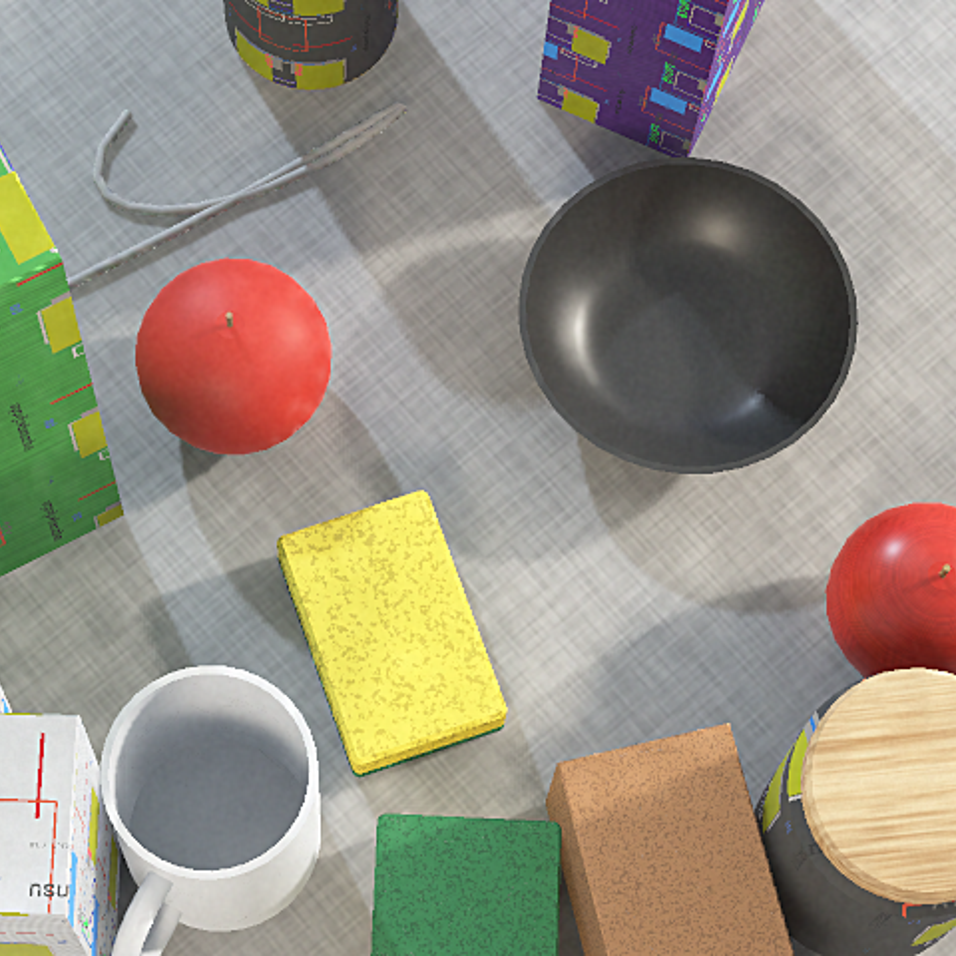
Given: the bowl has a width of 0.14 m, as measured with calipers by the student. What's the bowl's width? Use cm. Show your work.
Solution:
Physical size ~ 14.0 cm (from the question)
So the width is 14.0 cm.
